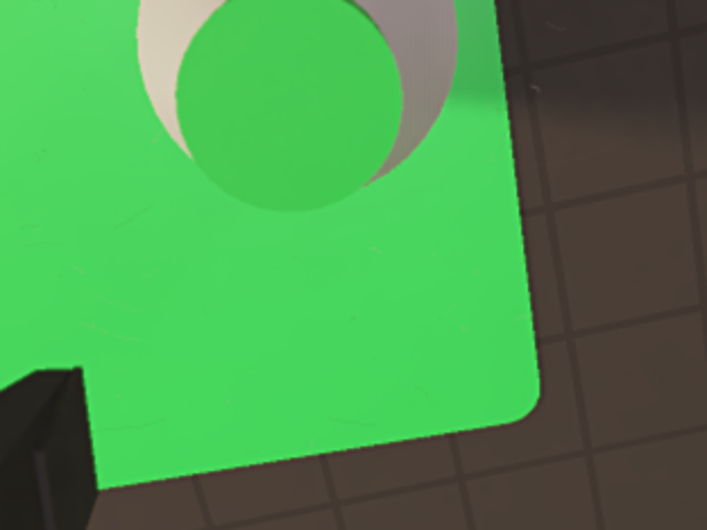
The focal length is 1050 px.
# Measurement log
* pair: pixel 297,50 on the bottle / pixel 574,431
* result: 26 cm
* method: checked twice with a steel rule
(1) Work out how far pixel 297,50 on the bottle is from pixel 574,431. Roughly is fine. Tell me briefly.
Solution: A straight line from pixel 297,50 on the bottle to pixel 574,431 would be 26 cm long.
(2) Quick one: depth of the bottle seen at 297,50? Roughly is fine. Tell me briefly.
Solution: Seen from the camera, the bottle seen at 297,50 lies at a depth of 14 cm.
